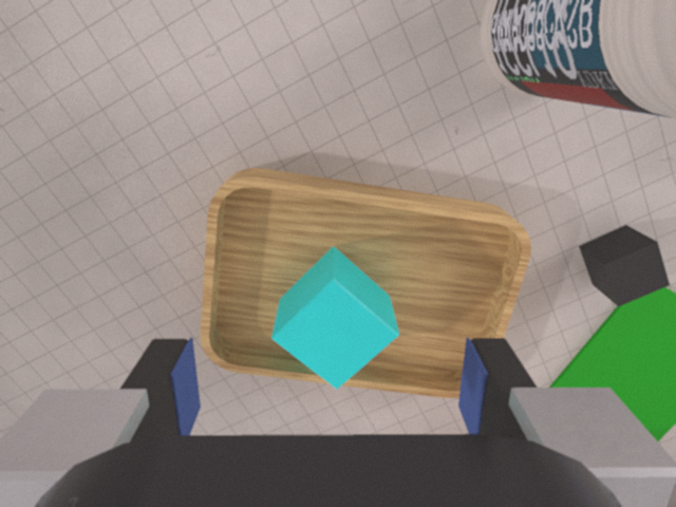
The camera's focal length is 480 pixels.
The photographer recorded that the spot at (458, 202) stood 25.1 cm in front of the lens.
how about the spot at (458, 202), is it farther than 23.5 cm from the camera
Yes
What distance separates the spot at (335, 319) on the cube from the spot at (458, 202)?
Roughly 9 cm
